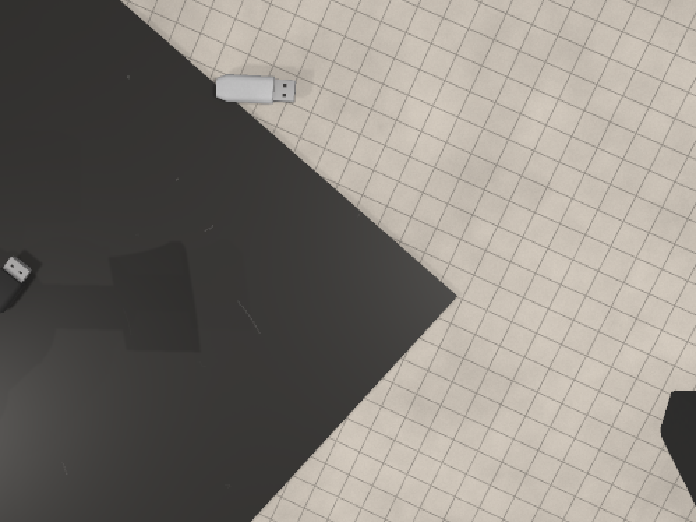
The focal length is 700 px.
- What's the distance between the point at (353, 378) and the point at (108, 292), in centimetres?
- 15.4cm
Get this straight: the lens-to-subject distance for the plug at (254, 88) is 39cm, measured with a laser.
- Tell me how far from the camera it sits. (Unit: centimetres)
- 39cm
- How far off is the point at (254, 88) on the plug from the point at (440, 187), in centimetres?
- 11.9cm
